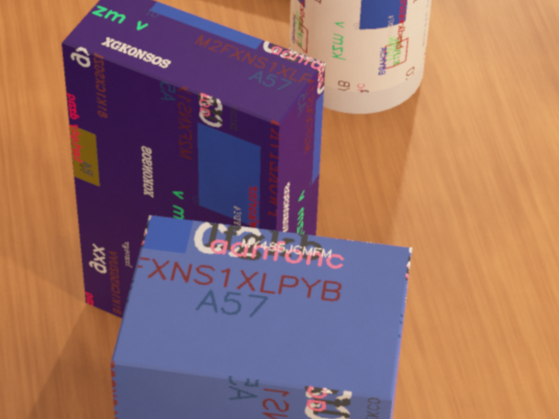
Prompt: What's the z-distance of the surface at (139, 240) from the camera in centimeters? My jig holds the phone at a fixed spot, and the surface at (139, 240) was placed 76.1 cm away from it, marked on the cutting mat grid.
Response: 76.1 centimeters

